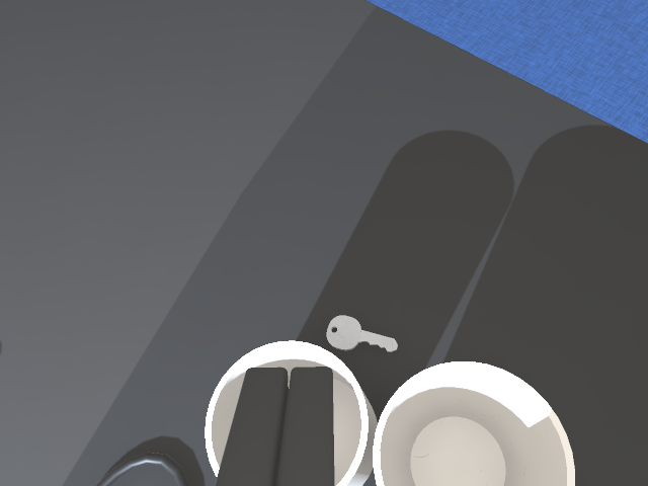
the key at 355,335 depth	33 centimeters
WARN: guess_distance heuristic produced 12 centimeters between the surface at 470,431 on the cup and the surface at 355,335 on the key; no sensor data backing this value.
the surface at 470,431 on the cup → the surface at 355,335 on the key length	9 centimeters
